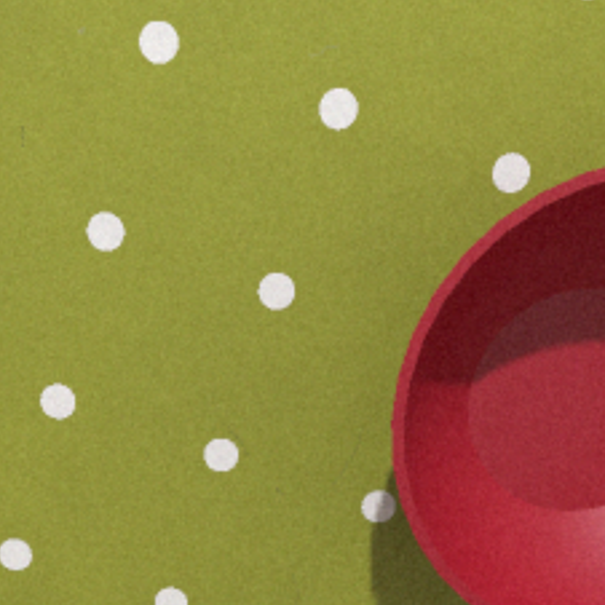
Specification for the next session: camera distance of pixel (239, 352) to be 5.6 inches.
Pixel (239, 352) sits 7.7 inches from the camera.
